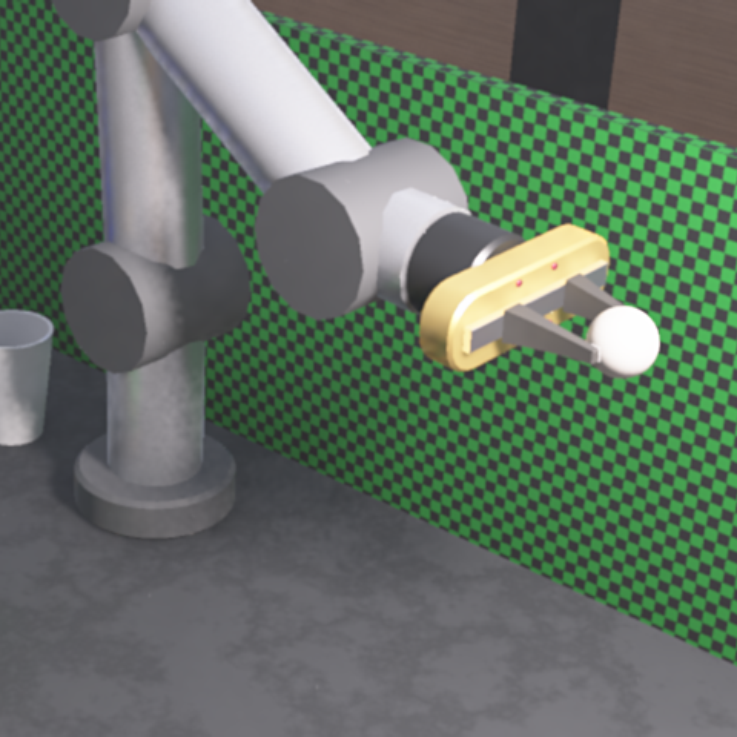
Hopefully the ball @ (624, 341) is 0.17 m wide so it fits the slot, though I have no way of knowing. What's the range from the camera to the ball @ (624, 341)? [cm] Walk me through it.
Actual size ≈ 3.4 cm
Endpoints: (601, 348), (656, 333)
Apparent size = √((656 − 601)² + (348 − 333)²) = 57 px
Focal length ≈ 1810 px
Depth = focal length × actual size / apparent size = 1810 × 3.4 / 57 = 108.0 cm
